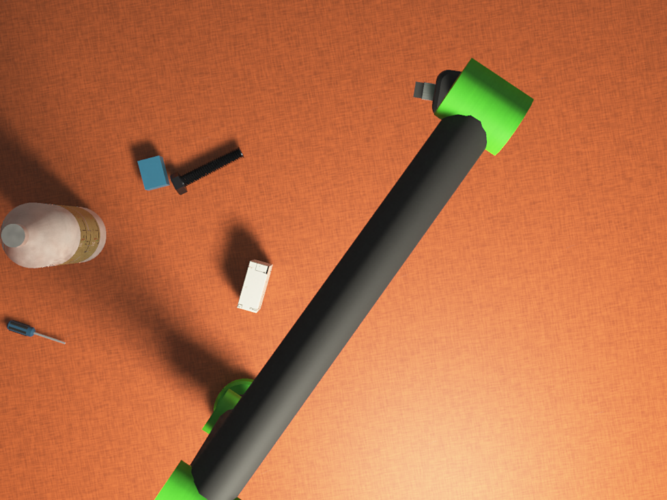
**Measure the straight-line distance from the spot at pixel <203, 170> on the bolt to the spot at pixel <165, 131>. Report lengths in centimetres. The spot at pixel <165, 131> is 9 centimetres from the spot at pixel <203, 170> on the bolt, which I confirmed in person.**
9

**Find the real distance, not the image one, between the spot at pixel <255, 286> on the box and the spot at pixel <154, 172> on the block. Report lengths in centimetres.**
24

